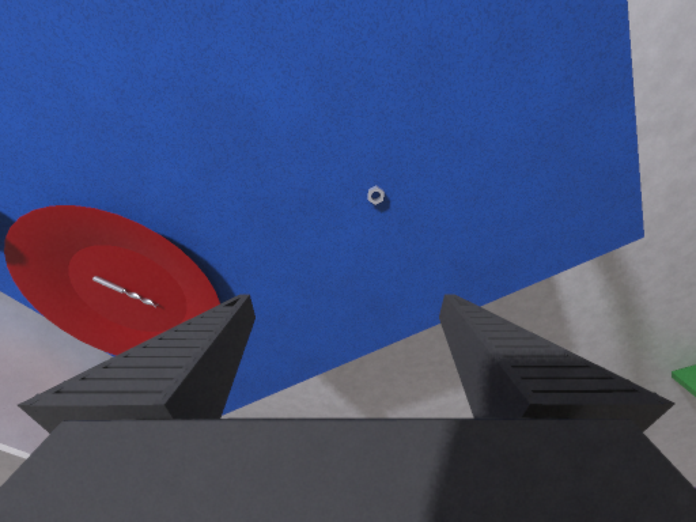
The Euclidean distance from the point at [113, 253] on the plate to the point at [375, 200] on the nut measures 13 in.
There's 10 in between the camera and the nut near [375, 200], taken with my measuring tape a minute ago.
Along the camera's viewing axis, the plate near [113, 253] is 12 in out.
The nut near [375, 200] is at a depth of 10 in.
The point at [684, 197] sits 38 in from the camera.
